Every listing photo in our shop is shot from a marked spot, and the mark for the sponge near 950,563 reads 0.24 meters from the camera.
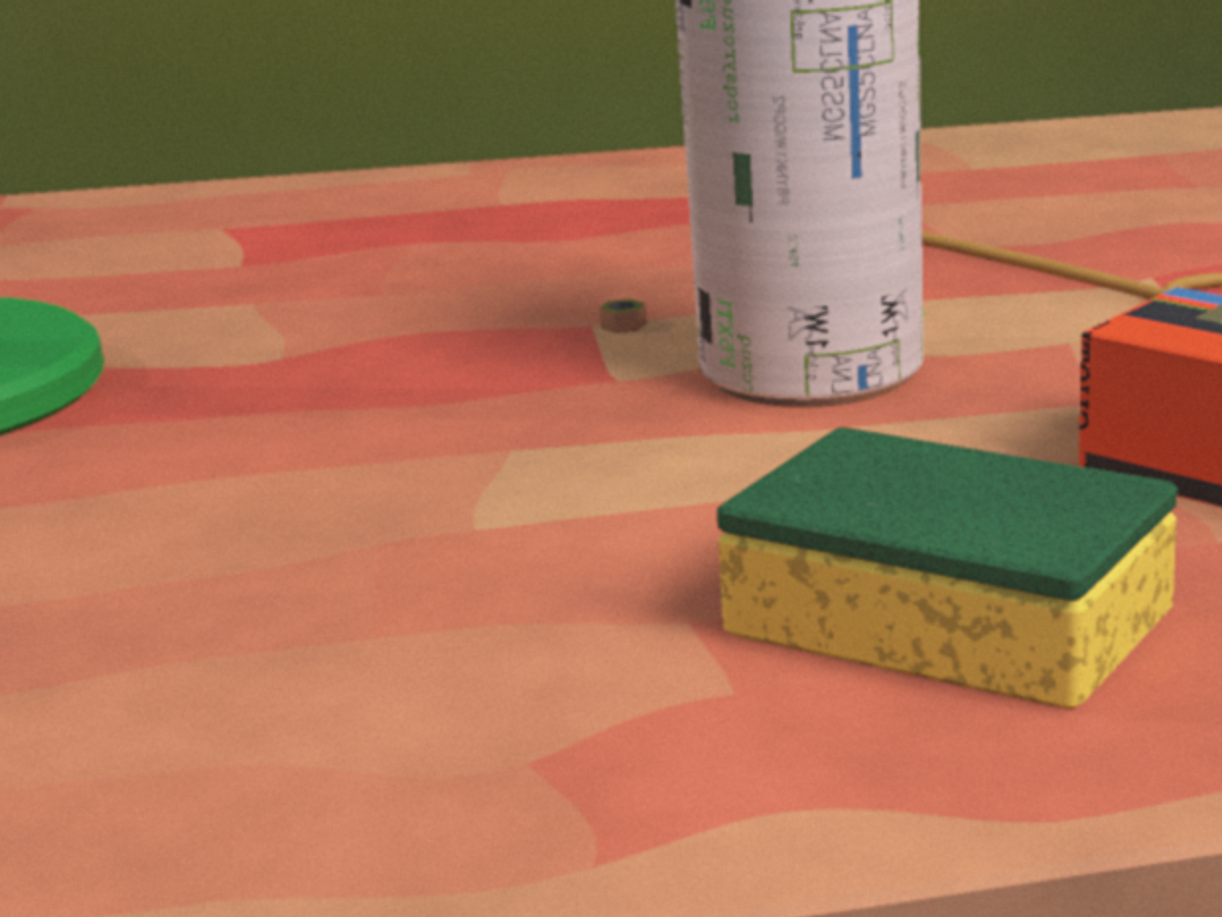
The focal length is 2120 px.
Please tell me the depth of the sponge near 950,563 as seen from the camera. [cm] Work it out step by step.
Distance ≈ 24.0 cm (from the question)
Answer: 24.0 cm
